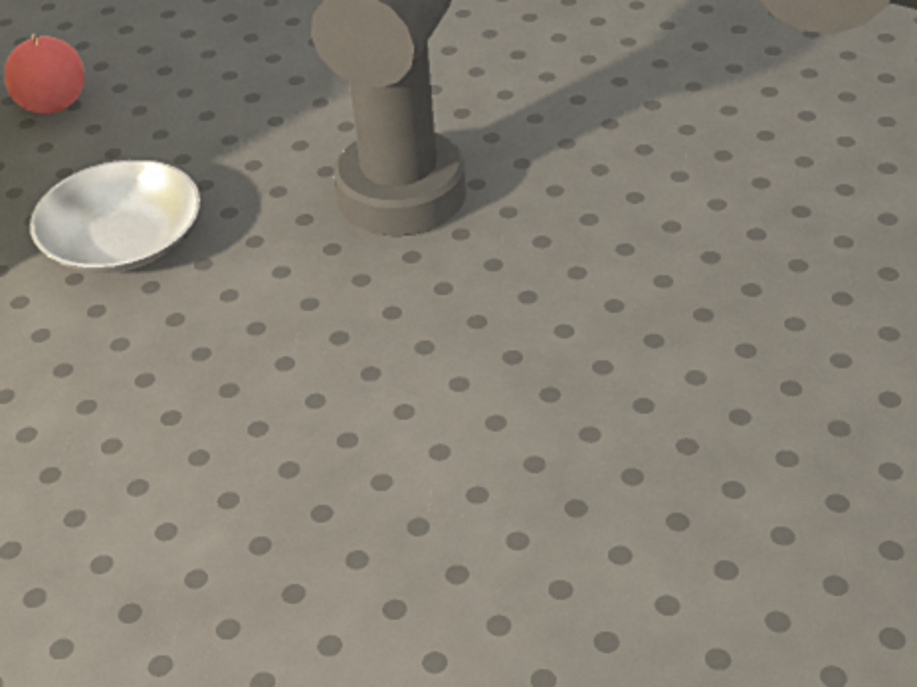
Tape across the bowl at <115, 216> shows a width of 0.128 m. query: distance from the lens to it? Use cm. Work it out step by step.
Real span ≈ 12.8 cm (from the question)
Edges: (33, 237), (197, 196)
Span in pixels = √((197 - 33)² + (237 - 196)²) = 169 px
Focal length ≈ 1510 px
Depth = focal length · real span / span in pixels = 1510 · 12.8 / 169 = 114.4 cm
